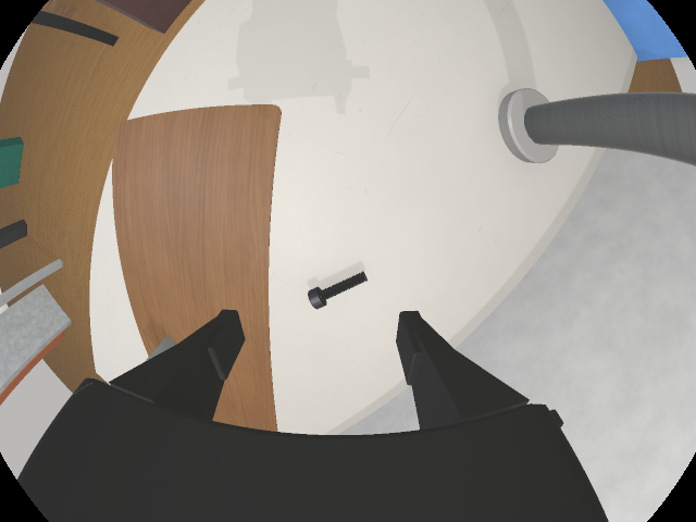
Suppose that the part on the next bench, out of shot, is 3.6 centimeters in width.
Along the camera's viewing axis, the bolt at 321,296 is 26.3 centimeters out.
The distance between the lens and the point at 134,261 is 25.8 centimeters.
